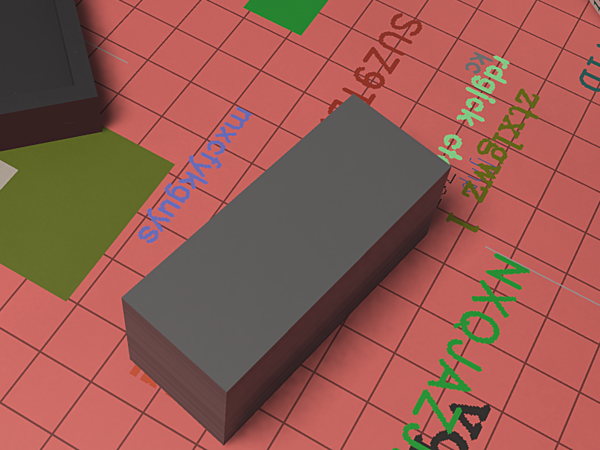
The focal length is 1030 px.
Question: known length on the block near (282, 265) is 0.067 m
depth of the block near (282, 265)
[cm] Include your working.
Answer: Physical size = 6.7 cm (your figure)
Edge pixels: (158, 386), (404, 130)
Size in the image = √((404 - 158)² + (386 - 130)²) = 355 px
Depth = focal length · physical size / size in the image = 1030 · 6.7 / 355 = 19.4 cm
